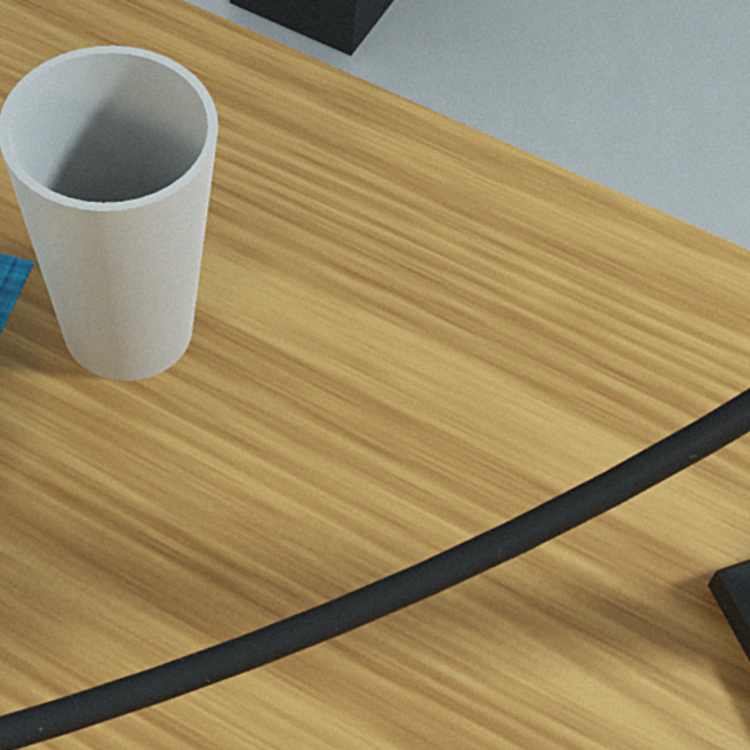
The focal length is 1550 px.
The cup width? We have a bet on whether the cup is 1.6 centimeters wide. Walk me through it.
Distance from the camera: about 47.5 cm
Endpoints: (31, 240), (210, 180)
Apparent span = sqrt((210 - 31)^2 + (240 - 180)^2) = 189 px
Real span = distance from the camera * apparent span / focal length = 47.5 * 189 / 1550 = 5.8 cm
